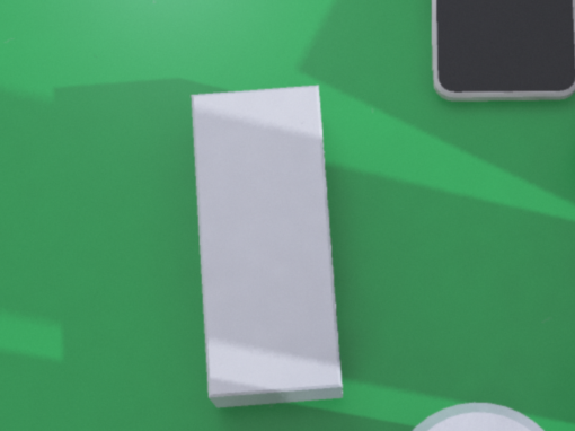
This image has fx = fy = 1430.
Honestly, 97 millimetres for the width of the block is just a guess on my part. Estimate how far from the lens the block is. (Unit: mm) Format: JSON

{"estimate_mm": 615}

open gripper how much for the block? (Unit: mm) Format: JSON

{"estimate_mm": 56}

